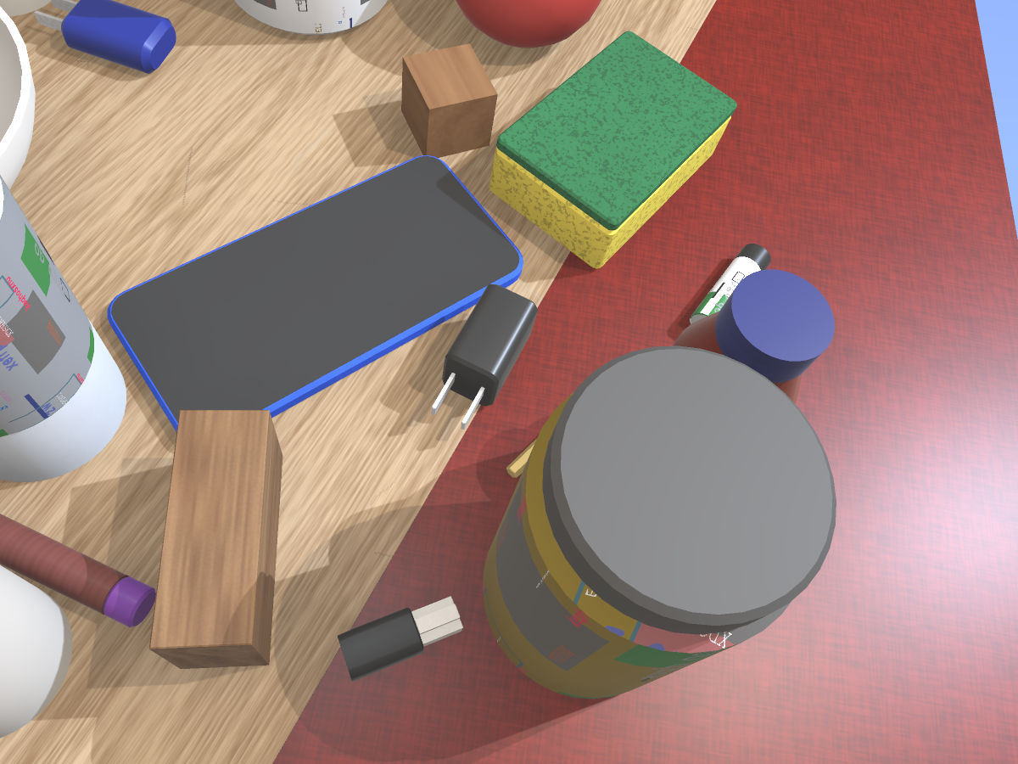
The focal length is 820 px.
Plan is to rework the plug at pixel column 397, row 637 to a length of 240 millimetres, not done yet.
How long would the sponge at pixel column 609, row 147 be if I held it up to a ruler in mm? about 105 millimetres
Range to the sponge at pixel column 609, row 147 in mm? about 358 millimetres
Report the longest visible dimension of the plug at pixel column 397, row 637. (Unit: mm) about 41 millimetres
